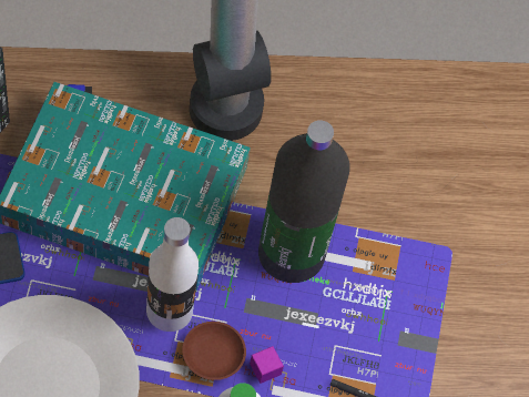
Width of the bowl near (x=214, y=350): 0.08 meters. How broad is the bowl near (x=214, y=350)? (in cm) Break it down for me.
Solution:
Physical size ≈ 8.0 cm (as stated)
There's nothing to calculate: the width is 8.0 cm.
